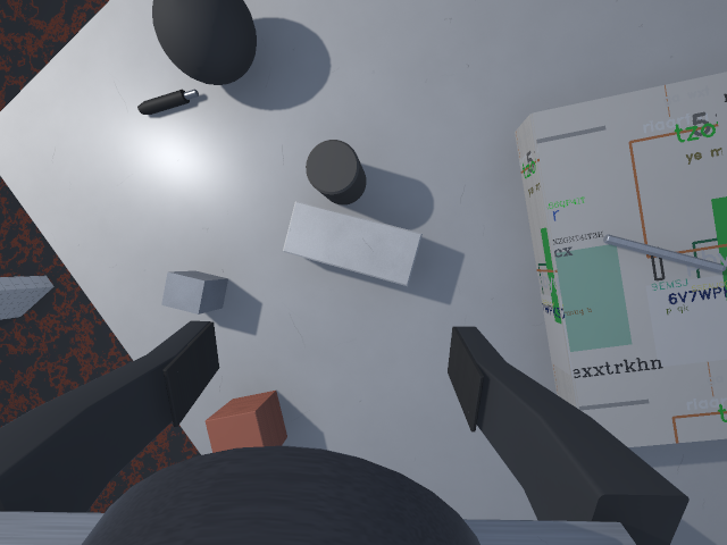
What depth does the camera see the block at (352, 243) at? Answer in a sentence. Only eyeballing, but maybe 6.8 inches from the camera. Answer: The range from the camera to the block at (352, 243) is 9.3 inches.
